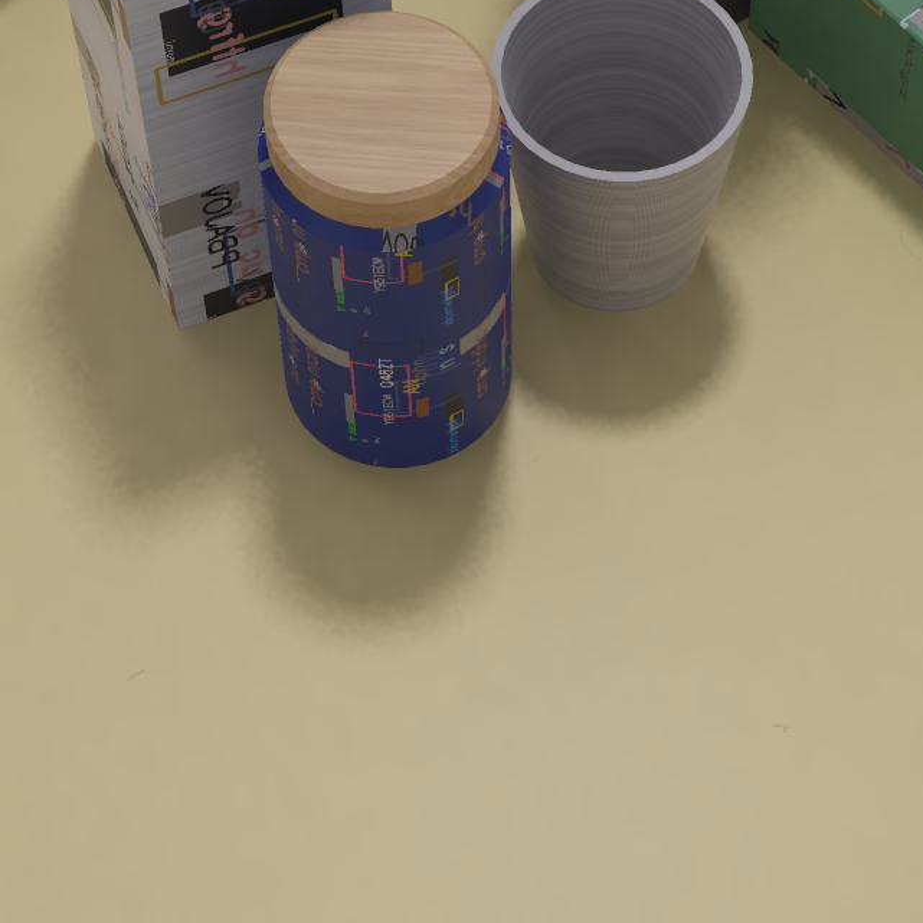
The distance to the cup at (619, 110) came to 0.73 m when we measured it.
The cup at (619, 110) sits 0.73 m from the camera.
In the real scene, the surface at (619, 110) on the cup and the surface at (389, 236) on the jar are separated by 0.113 m, point to point.
